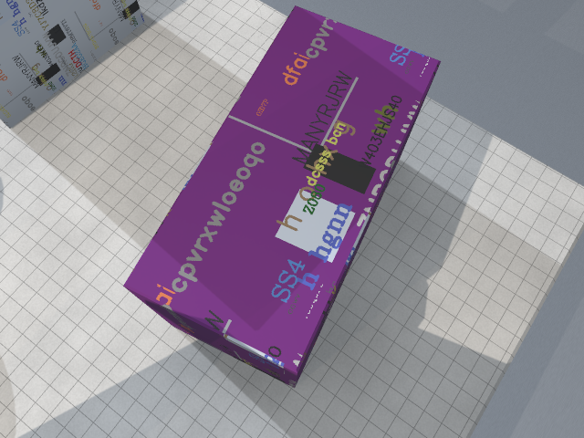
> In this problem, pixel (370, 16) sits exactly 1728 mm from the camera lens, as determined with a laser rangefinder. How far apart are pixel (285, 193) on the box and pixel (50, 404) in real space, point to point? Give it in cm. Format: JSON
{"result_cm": 16.8}
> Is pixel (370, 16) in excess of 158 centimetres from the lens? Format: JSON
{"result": true}
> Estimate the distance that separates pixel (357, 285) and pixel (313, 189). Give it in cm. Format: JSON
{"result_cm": 9.8}
